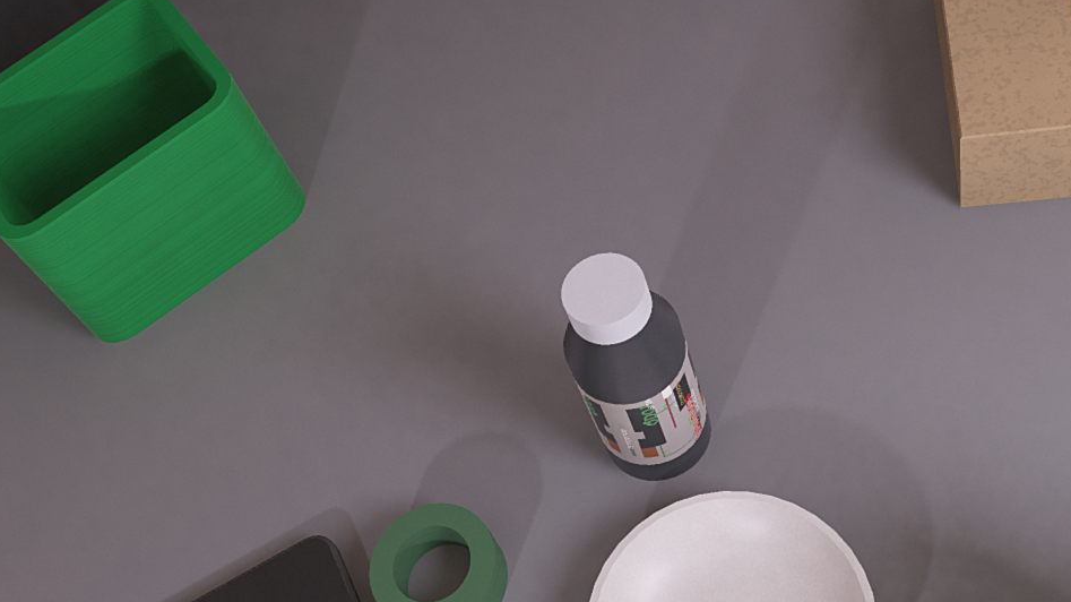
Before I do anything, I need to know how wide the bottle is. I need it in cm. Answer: roughly 4.2cm
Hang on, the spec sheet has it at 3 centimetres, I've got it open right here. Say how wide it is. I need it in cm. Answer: 3cm
